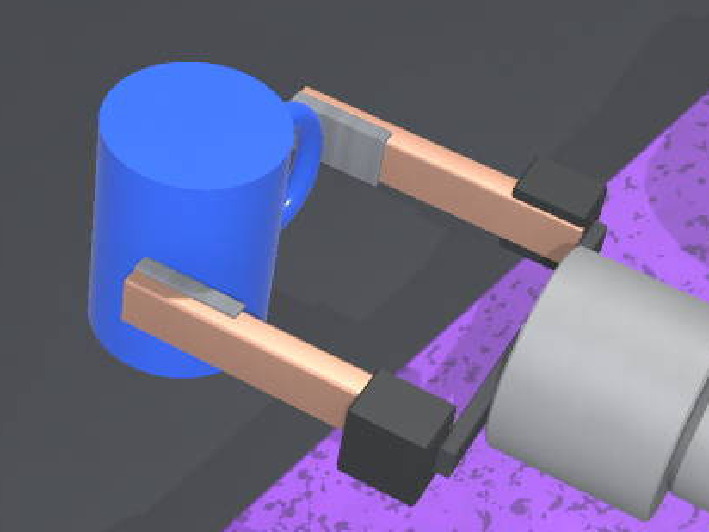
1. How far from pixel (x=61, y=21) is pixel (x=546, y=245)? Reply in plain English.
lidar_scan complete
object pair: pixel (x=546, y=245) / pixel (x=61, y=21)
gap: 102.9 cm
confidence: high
The segment joining pixel (x=546, y=245) and pixel (x=61, y=21) has a length of 102.9 cm.
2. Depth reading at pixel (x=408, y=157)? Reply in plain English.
Measured from the camera, pixel (x=408, y=157) is 56.8 cm away.
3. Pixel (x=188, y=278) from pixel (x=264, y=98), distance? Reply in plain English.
In the real scene, pixel (x=188, y=278) and pixel (x=264, y=98) are separated by 5.4 cm, point to point.
